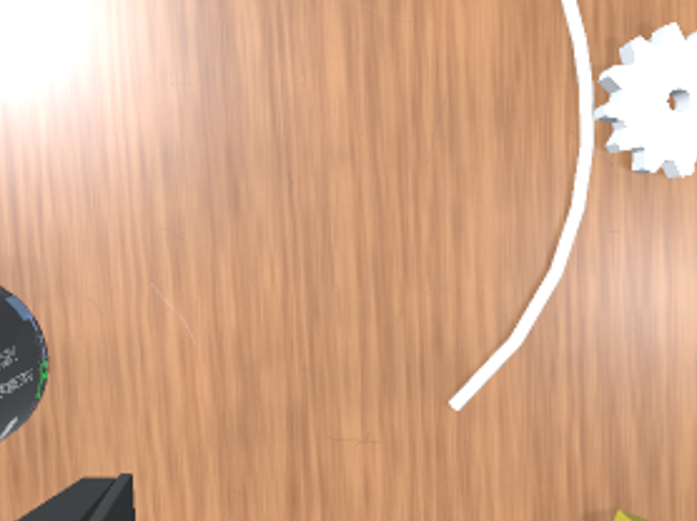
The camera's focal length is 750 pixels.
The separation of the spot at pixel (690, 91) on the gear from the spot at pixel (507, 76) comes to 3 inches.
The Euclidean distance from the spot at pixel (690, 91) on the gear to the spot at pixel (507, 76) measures 3 inches.
